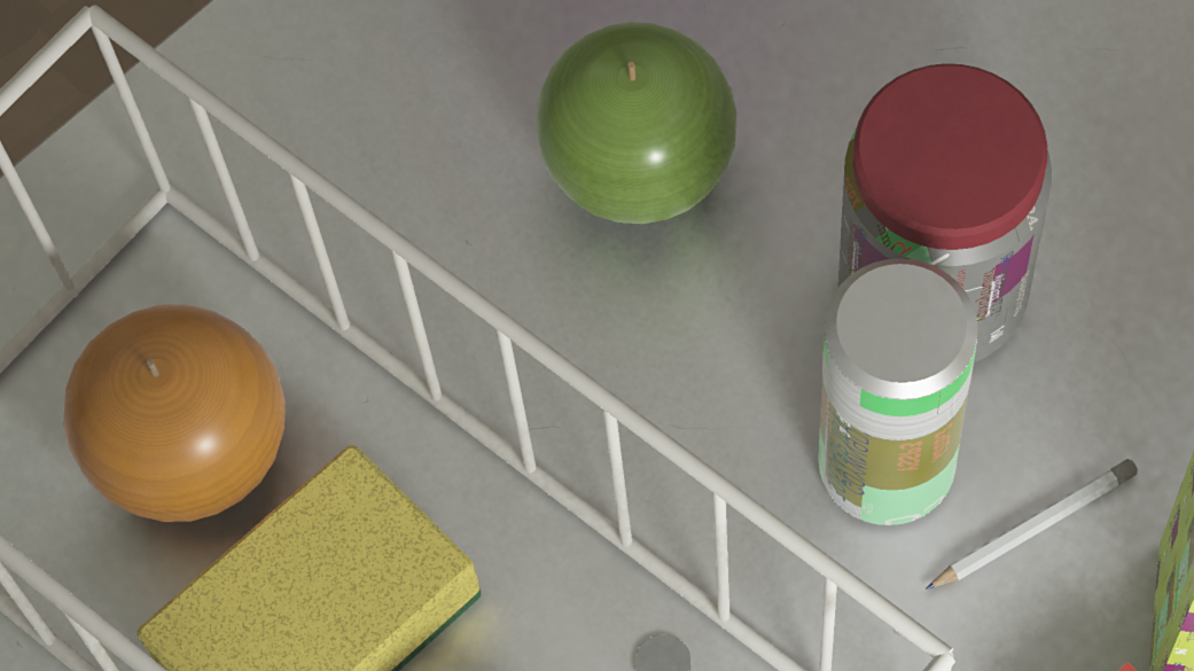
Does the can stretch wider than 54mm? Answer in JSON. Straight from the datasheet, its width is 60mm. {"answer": true}
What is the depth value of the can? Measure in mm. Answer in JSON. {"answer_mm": 1168}
